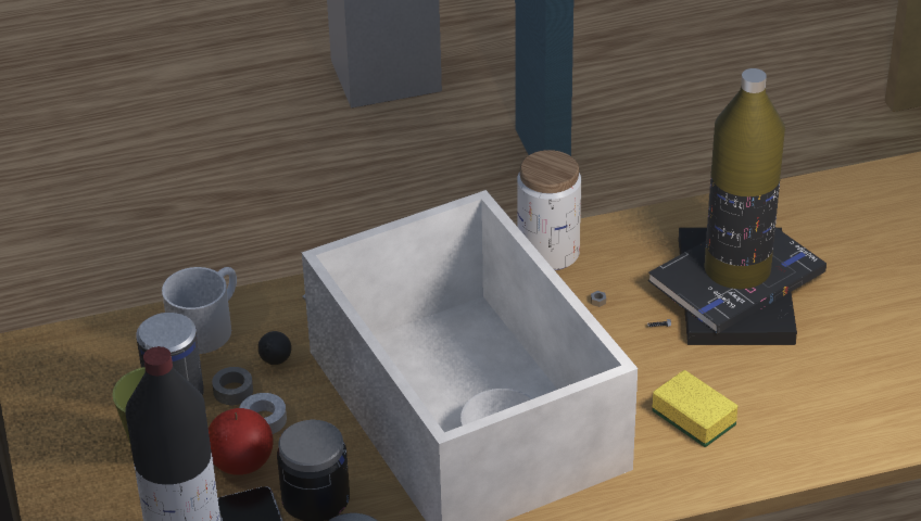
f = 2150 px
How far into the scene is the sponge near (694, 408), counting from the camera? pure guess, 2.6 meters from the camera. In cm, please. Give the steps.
Real span ≈ 9.8 cm
Opposite edges: (661, 385), (727, 430)
Span in pixels = √((727 - 661)² + (430 - 385)²) = 80 px
Depth = focal length · real span / span in pixels = 2150 · 9.8 / 80 = 263.4 cm
